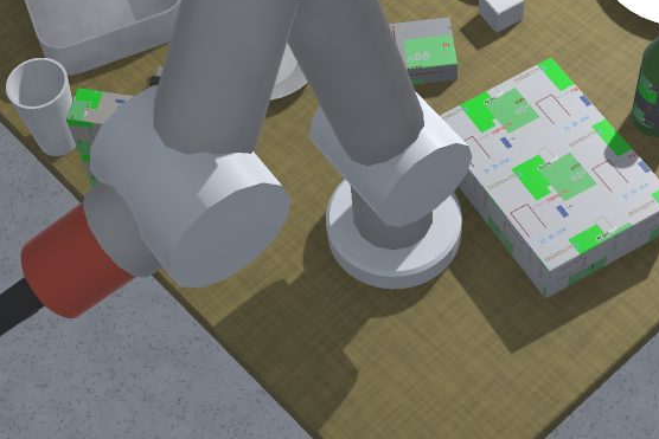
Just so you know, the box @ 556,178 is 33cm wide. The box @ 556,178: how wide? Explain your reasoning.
Physical span = 33.0 cm (from the question)
There's nothing to calculate: the width is 33.0 cm.
